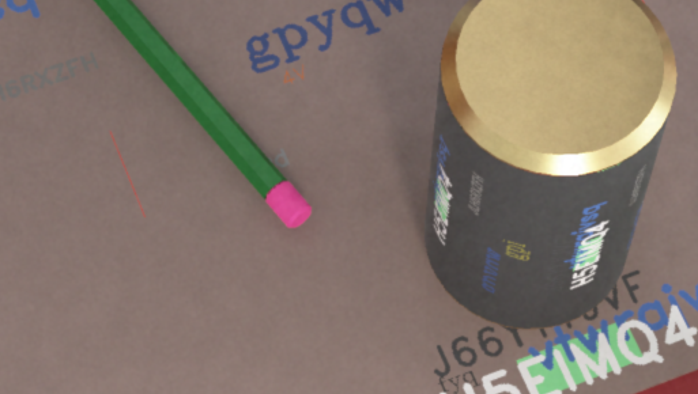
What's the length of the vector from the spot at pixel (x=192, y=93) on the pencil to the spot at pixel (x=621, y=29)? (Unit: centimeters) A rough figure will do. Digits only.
17

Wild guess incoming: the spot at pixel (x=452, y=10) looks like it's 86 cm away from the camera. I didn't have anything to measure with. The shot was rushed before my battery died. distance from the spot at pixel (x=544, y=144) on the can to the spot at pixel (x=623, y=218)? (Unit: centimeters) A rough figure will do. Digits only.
6

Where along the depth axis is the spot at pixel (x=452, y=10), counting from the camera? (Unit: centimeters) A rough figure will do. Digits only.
81

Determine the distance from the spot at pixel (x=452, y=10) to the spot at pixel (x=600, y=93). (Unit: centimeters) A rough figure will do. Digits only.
16

